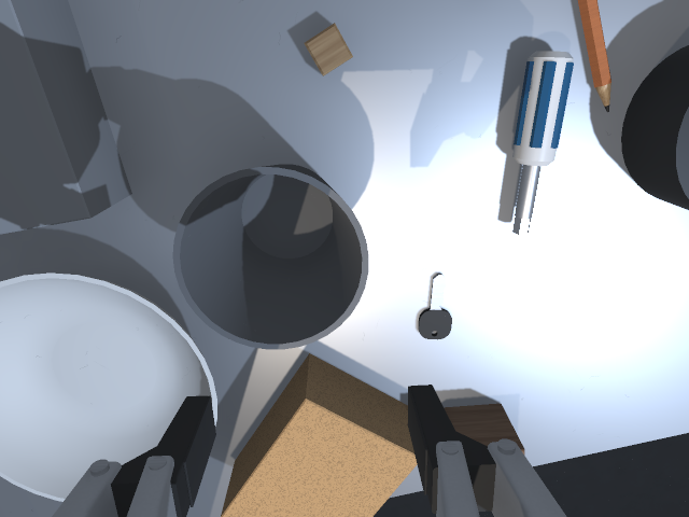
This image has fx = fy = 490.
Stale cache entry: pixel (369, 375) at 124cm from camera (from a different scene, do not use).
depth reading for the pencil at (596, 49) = 26cm
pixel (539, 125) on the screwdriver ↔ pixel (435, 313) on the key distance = 13cm
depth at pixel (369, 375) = 33cm
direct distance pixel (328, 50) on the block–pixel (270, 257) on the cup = 12cm
